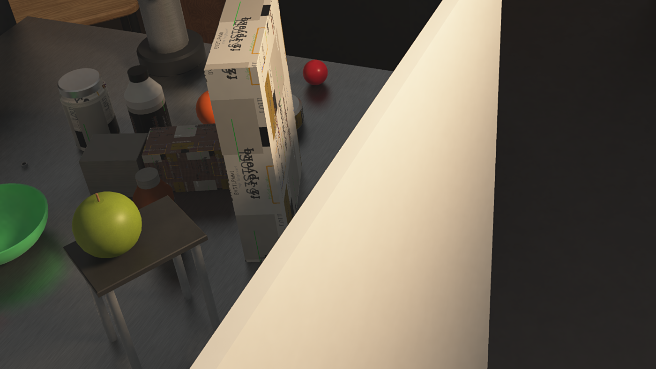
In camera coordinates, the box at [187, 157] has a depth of 47.5 inches.
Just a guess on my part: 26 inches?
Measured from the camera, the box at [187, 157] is 47.5 inches away.
